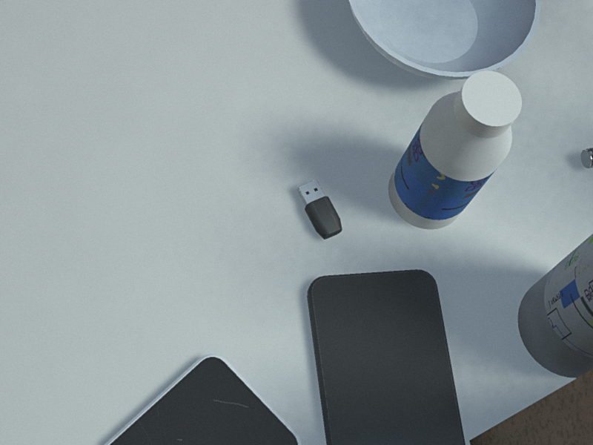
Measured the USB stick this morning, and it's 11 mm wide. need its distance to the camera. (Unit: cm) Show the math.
Physical size = 1.1 cm (from the question)
Opposite edges: (307, 215), (331, 202)
Size in pixels = √((331 - 307)² + (215 - 202)²) = 27 px
Focal length ≈ 1060 px
Distance = focal length × physical size / size in pixels = 1060 × 1.1 / 27 = 43.2 cm
